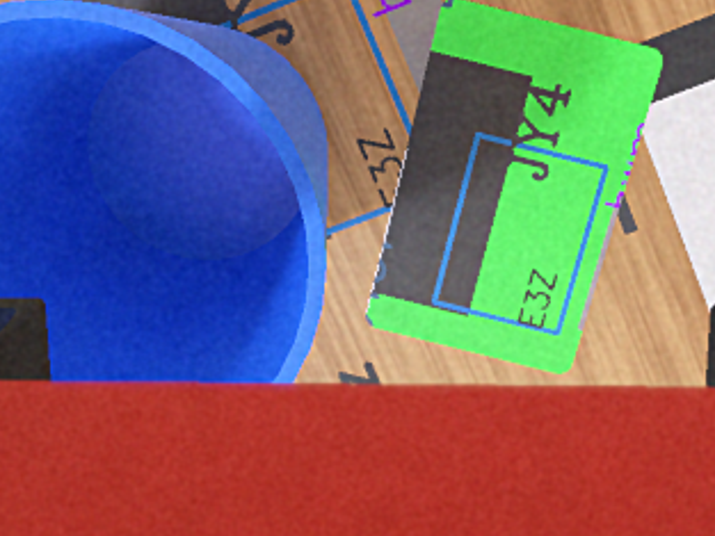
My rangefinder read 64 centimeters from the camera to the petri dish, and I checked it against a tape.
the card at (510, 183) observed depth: 25.7 centimeters
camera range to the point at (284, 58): 25.5 centimeters
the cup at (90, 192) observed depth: 26.6 centimeters
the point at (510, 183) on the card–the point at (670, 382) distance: 6.7 centimeters
